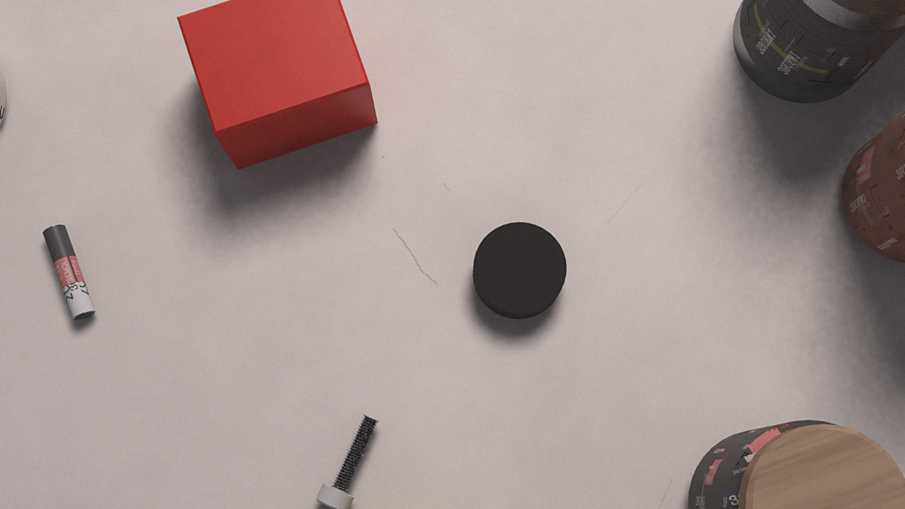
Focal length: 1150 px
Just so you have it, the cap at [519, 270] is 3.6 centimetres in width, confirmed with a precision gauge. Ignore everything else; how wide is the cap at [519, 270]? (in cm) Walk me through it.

True size ≈ 3.6 cm (your figure)
No estimate is needed, so the answer is 3.6 cm.
